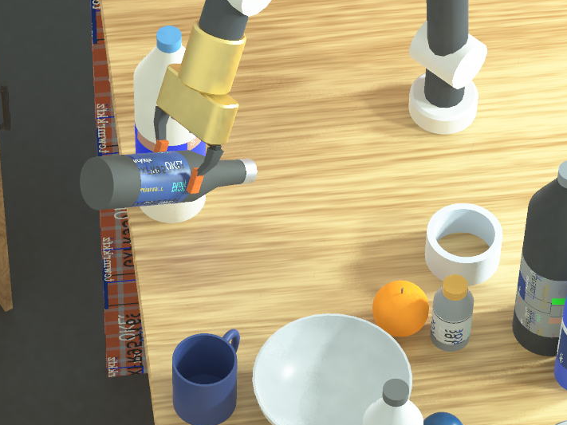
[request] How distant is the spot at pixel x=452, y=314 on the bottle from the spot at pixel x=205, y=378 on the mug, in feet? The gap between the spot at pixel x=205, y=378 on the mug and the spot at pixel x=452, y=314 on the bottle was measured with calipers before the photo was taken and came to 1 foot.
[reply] 1 foot, as you mentioned.
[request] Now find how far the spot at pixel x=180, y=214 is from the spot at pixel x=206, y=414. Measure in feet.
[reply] It comes to 1 foot.
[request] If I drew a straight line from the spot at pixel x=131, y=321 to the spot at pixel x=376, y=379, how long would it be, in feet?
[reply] Straight line: 3.6 feet.
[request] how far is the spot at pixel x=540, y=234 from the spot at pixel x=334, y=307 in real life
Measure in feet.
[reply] 1.1 feet
